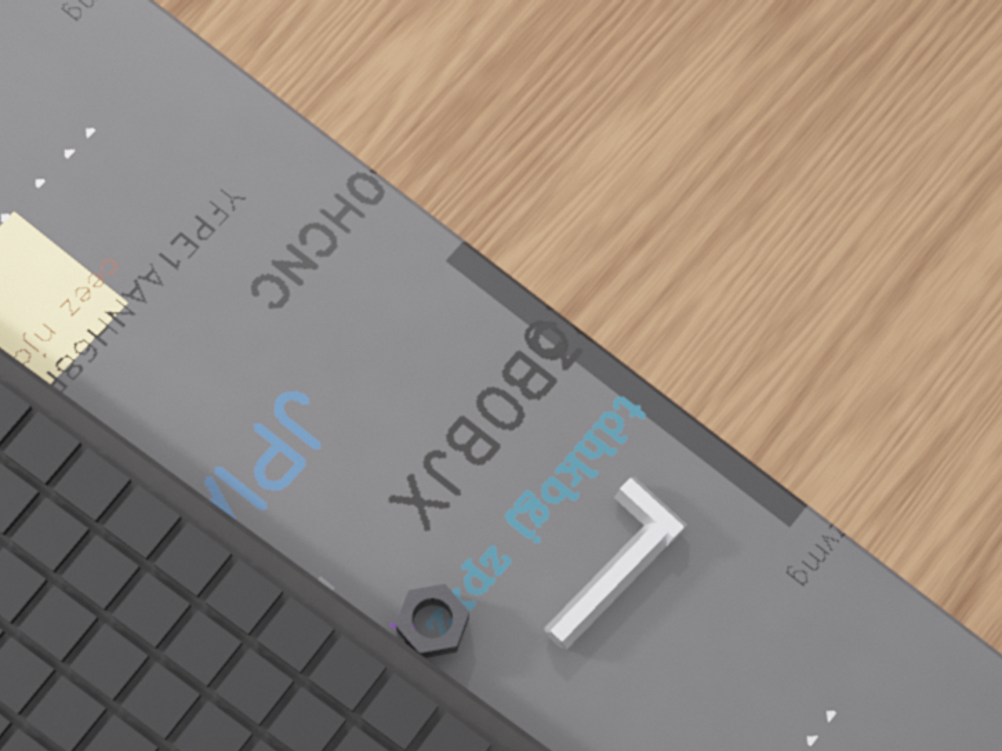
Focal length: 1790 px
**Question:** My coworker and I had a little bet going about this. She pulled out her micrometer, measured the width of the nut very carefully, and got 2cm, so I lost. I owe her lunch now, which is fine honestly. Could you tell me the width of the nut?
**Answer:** 2cm

